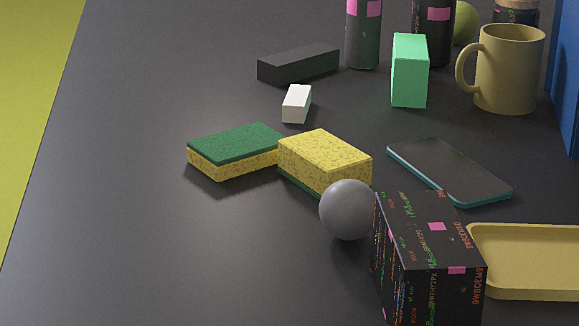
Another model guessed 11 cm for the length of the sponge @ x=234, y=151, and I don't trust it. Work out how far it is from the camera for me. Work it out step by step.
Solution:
Actual size ~ 9.7 cm
Edges: (192, 164), (278, 141)
Size in pixels = sqrt((278 - 192)**2 + (164 - 141)**2) = 89 px
Focal length ~ 810 px
Distance = focal length * actual size / size in pixels = 810 * 9.7 / 89 = 88.3 cm
